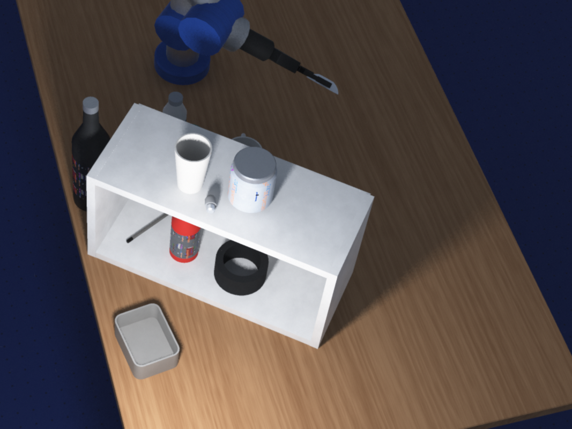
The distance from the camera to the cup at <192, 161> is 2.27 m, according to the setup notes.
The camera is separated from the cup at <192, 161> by 2.27 m.
